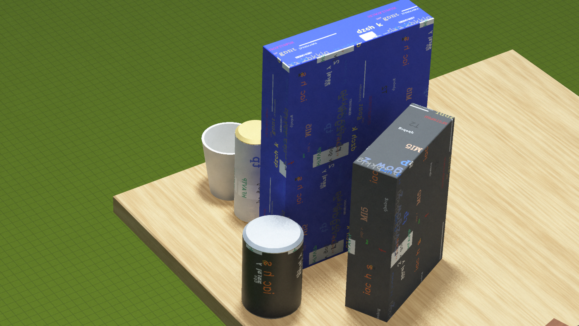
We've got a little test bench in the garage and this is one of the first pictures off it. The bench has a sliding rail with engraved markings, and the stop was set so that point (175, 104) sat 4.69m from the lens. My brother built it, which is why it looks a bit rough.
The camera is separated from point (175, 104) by 4.69m.
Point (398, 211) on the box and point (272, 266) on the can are 0.17m apart.
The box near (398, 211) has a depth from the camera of 2.44m.
